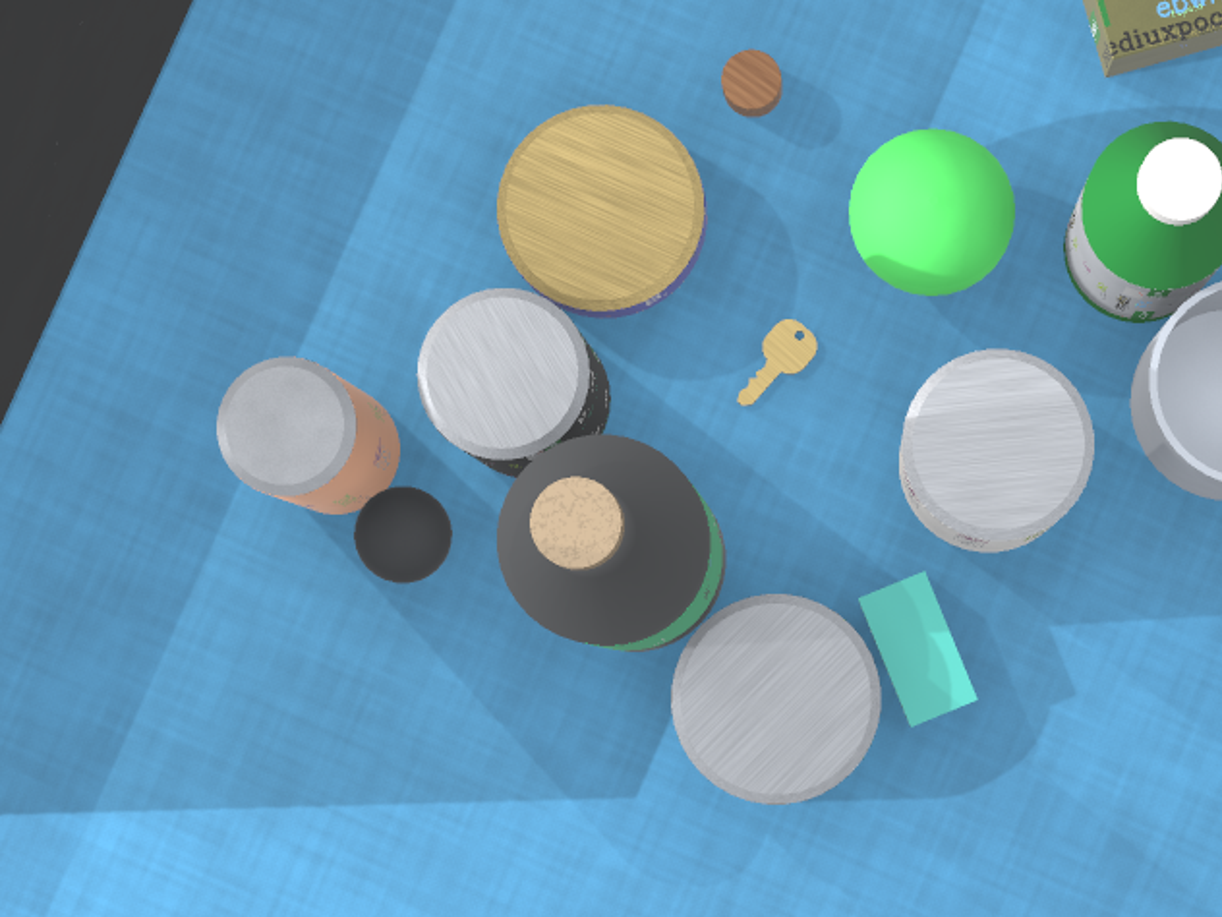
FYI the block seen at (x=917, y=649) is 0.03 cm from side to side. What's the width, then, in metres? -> I think there's been a mix-up: it looks like 0.03 m, not 0.03 cm.
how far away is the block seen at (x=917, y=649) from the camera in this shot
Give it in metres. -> ~1.41 m
